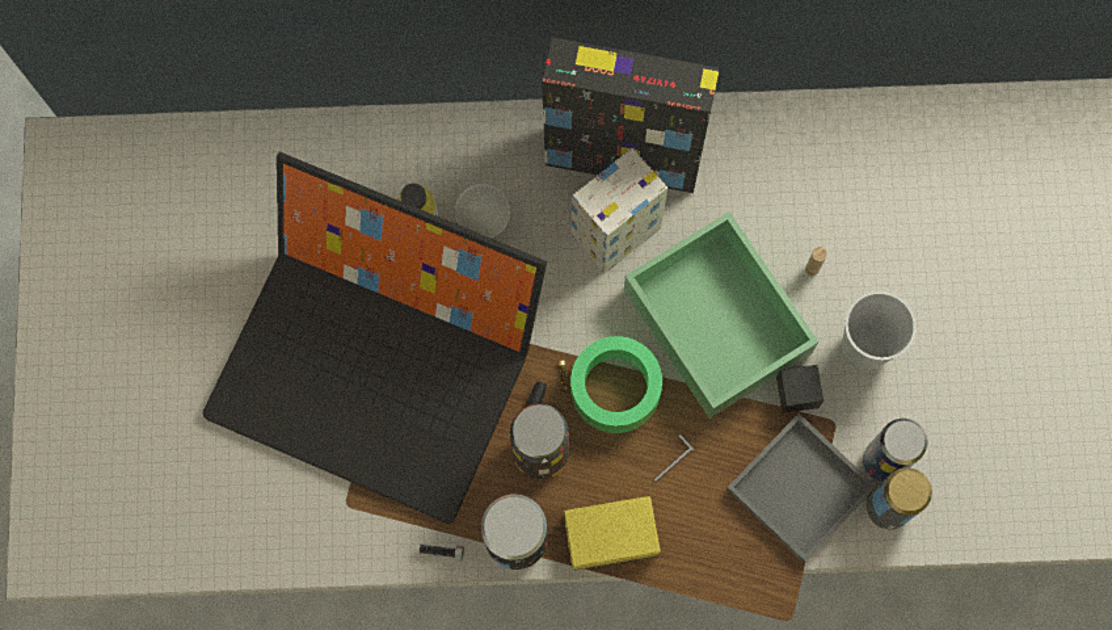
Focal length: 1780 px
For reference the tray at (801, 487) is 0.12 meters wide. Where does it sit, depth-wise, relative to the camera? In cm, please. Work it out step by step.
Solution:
Real size = 12.0 cm, as given
Opposite edges: (763, 451), (840, 524)
Apparent size = sqrt((840 - 763)^2 + (524 - 451)^2) = 106 px
Distance = focal length * real size / apparent size = 1780 * 12.0 / 106 = 201.5 cm
